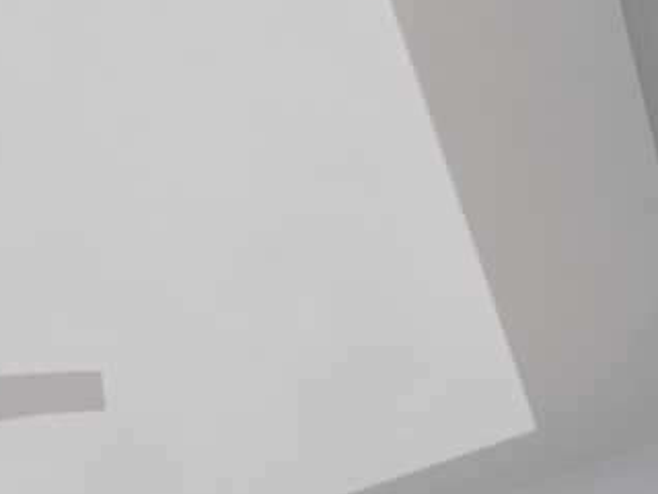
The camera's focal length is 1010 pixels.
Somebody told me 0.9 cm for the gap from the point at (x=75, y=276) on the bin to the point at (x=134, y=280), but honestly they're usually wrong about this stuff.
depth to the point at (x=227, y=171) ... 19.7 cm.
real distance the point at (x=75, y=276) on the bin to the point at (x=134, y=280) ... 1.2 cm.
